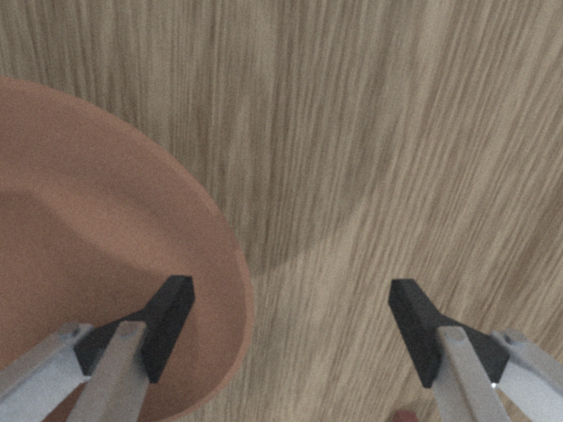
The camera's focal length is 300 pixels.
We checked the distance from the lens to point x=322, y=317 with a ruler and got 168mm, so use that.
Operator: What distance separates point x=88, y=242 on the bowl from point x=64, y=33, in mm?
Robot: Approx. 91mm
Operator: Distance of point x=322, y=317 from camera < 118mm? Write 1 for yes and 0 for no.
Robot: 0
